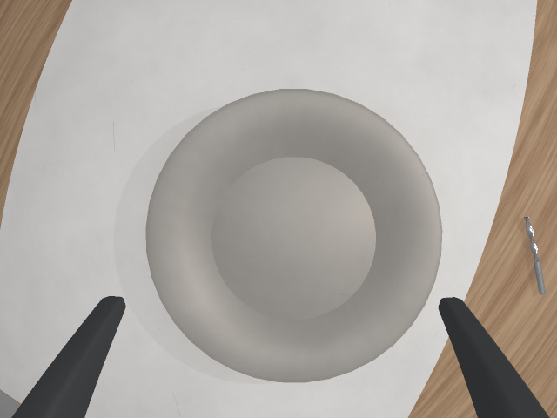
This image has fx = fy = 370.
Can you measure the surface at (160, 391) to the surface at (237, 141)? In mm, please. 181
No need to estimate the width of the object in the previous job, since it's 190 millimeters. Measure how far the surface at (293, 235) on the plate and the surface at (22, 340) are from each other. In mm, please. 238
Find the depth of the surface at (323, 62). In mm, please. 216
